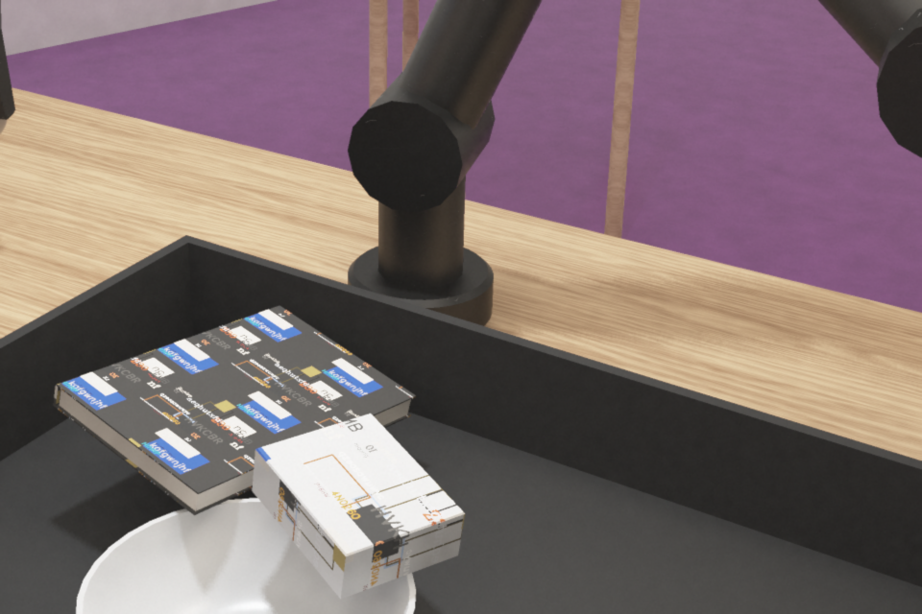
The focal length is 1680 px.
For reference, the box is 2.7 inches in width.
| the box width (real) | 2.7 inches |
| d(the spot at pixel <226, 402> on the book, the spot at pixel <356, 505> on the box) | 4.1 inches |
